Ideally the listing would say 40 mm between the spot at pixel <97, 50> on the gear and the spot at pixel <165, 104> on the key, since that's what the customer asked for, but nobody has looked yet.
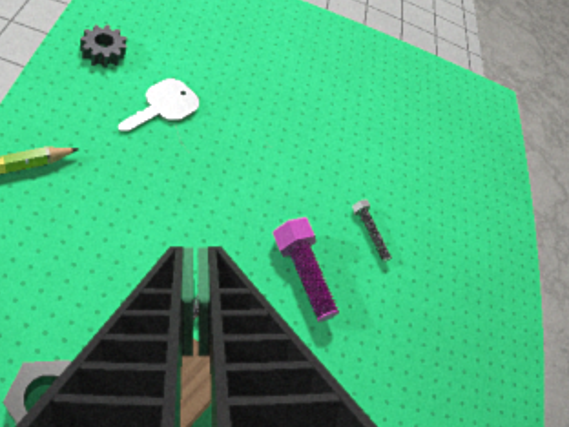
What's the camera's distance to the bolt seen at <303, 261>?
286 mm.
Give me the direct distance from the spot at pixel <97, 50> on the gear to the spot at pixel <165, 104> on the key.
52 mm.
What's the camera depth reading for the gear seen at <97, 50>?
315 mm.
